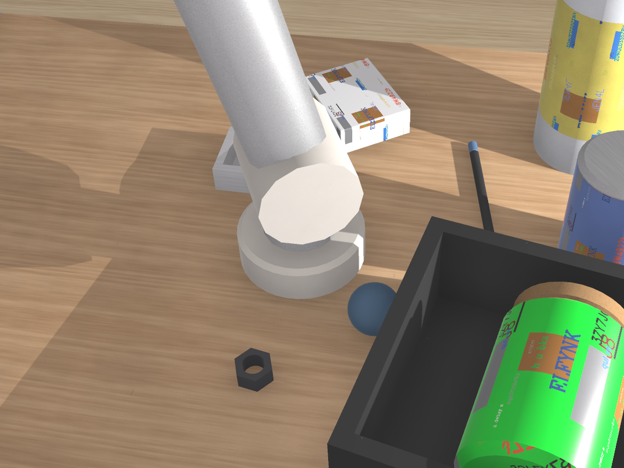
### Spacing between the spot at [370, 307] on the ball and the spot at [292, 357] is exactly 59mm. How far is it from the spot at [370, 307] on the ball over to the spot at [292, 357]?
59mm

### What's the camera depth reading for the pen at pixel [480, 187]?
652mm

